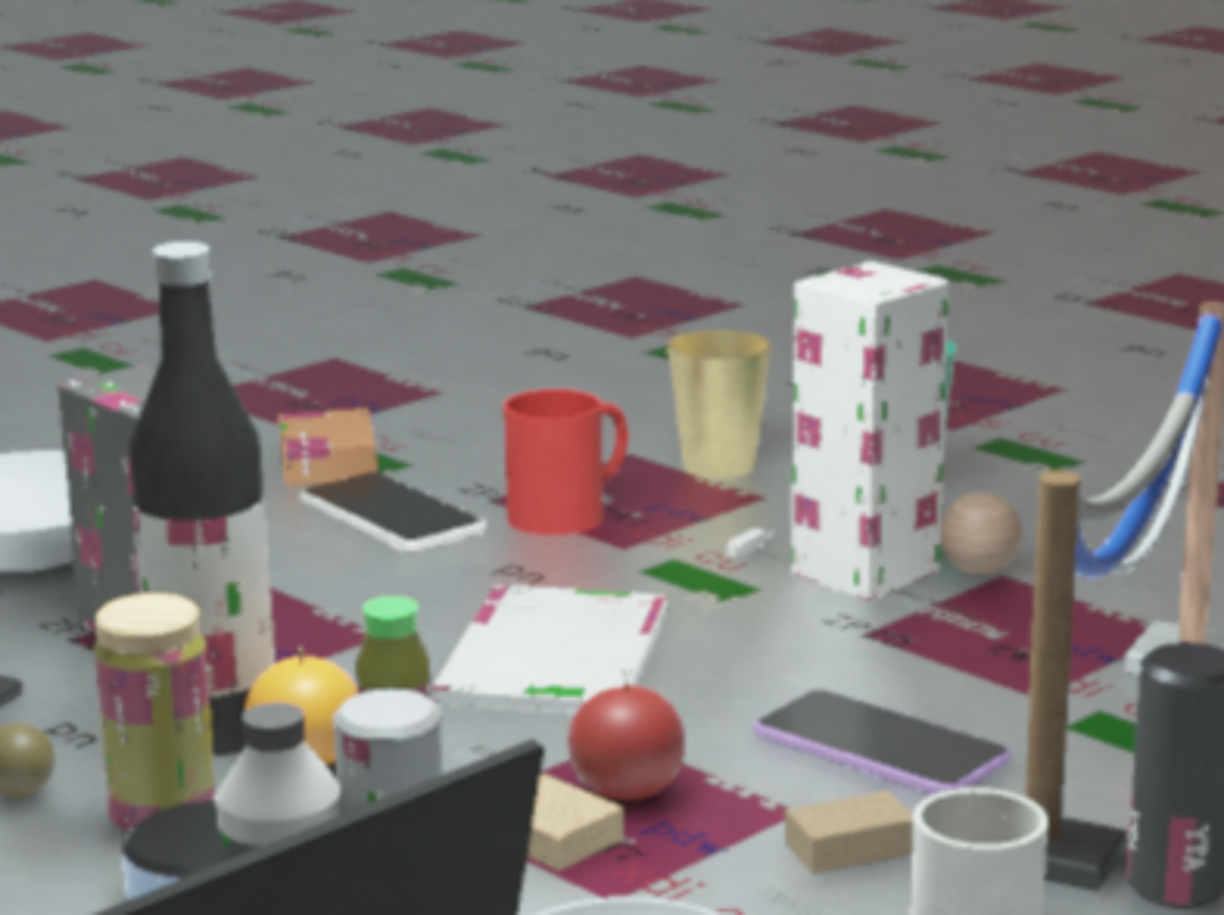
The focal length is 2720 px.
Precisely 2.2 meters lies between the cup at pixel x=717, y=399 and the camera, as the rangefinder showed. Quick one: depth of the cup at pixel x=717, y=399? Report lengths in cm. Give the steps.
Depth = 220.0 cm, as given
Answer: 220.0 cm
